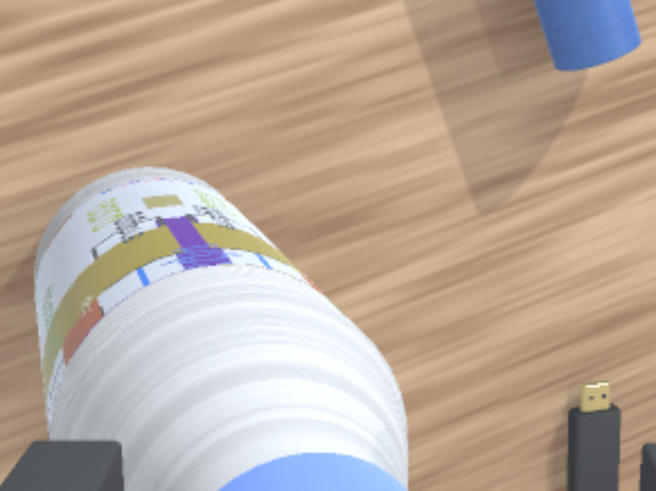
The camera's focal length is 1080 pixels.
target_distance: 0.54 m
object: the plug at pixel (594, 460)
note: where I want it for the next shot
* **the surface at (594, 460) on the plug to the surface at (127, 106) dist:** 0.15 m
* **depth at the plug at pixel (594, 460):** 0.28 m
